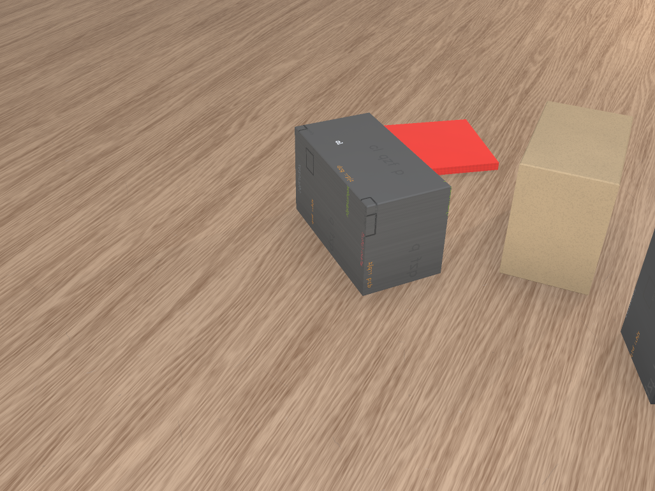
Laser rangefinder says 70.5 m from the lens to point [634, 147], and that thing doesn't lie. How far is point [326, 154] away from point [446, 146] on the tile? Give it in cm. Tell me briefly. About 19.6 cm apart.
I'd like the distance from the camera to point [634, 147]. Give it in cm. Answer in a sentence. About 70.5 cm, going by the photo. Is 70.5 m a typo?
